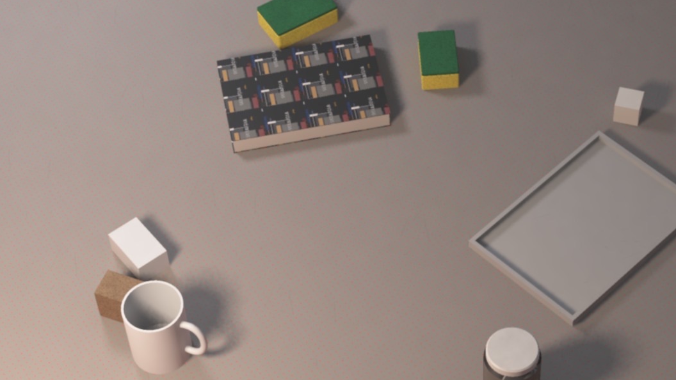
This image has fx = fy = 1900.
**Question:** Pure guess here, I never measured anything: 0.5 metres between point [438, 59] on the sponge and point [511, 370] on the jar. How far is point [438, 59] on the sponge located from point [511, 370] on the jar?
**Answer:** approx. 0.6 metres

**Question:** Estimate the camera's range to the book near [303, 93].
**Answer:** approx. 3 metres

